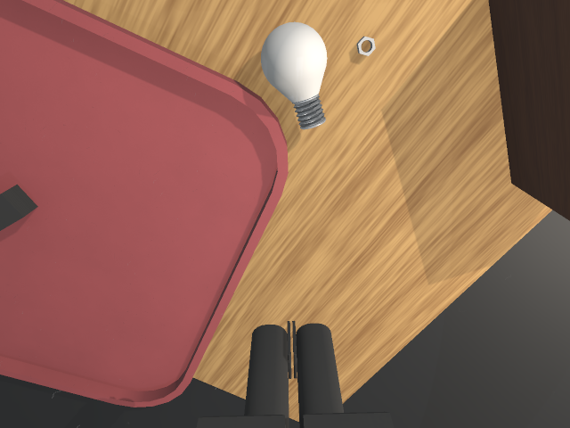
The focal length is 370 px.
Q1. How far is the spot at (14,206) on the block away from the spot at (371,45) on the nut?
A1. Approximately 25.3 cm

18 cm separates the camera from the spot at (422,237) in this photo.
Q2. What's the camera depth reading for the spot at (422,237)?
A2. 18 cm

